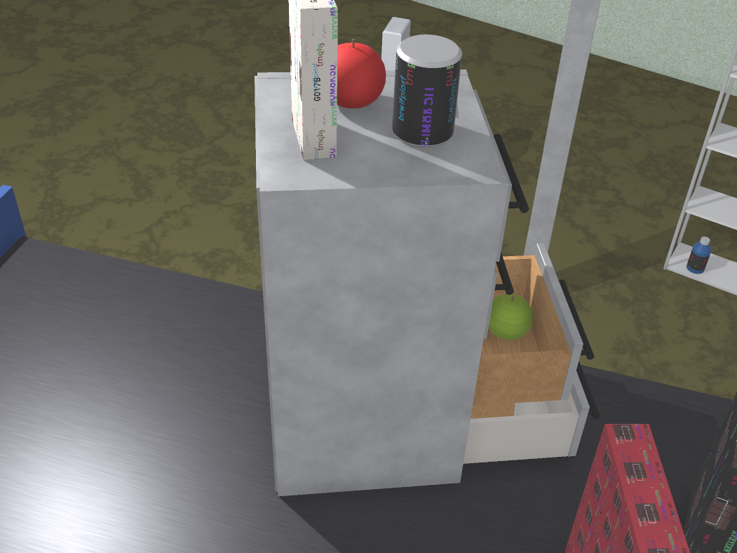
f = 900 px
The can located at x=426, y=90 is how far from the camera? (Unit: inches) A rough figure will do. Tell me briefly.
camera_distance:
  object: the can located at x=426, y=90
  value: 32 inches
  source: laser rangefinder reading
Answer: 32 inches, going by the figure you gave.
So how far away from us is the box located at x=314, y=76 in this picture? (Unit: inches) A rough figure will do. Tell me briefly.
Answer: That's 31 inches.
